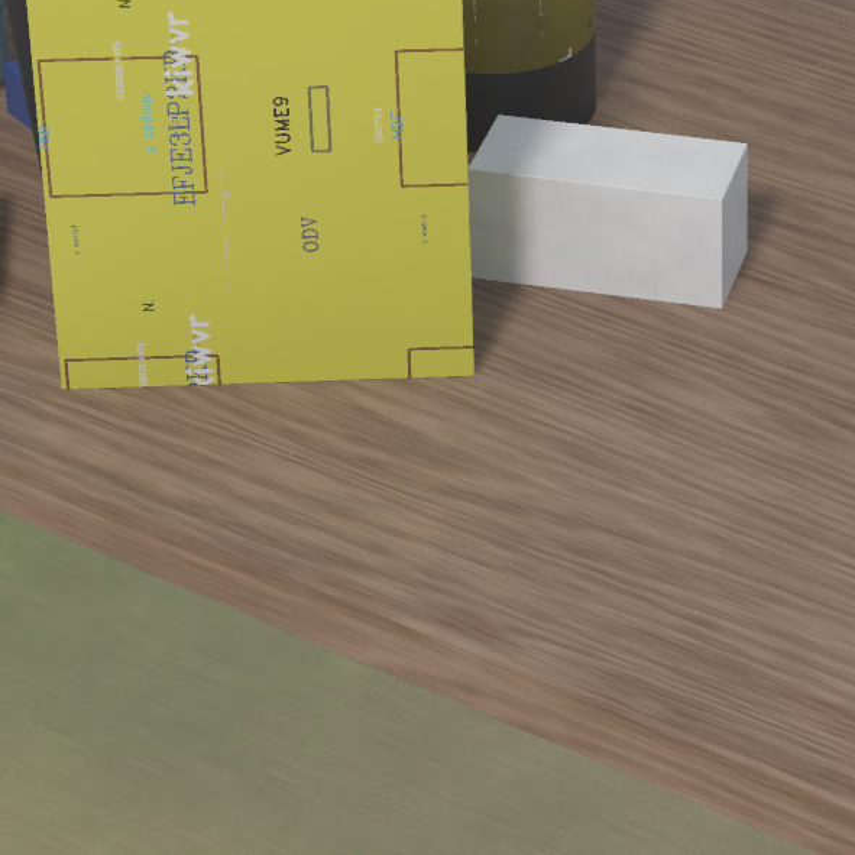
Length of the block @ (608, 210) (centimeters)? 12 cm
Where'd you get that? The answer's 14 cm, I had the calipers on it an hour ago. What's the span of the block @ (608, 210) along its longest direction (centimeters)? 14 cm
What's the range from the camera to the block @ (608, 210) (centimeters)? 213 cm
